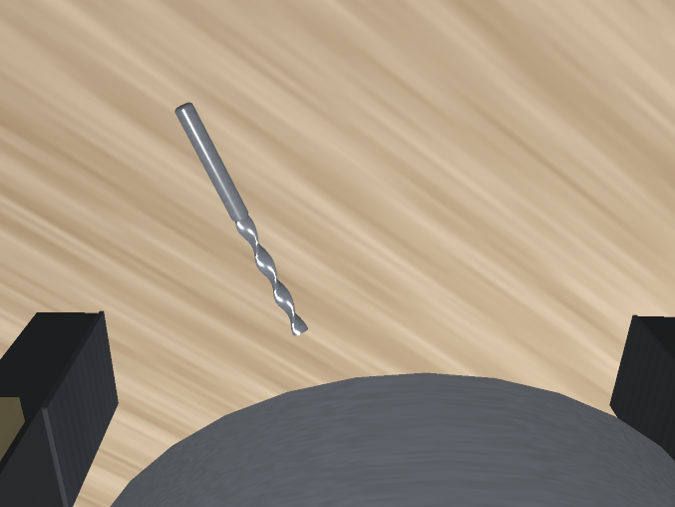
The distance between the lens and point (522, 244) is 18 centimetres.
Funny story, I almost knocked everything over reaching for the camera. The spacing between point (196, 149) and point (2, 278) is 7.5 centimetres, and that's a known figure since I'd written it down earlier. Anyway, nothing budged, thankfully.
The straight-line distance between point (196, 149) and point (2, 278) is 7.5 centimetres.
